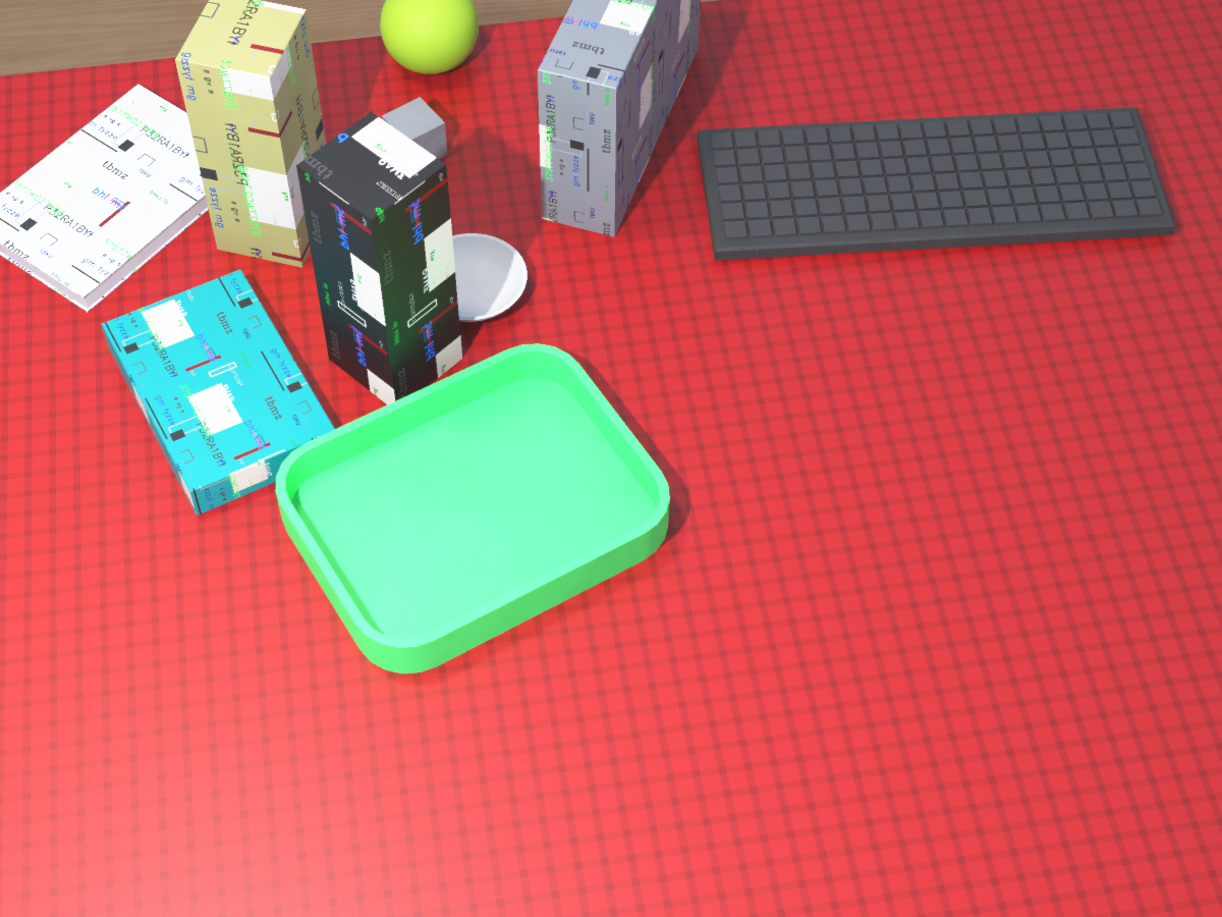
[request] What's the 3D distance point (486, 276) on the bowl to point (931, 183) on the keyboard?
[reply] ~0.36 m
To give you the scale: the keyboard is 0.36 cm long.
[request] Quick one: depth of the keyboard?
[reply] ~1.59 m
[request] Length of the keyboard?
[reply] It looks closer to 0.36 m, so I'd double-check that 0.36 cm.
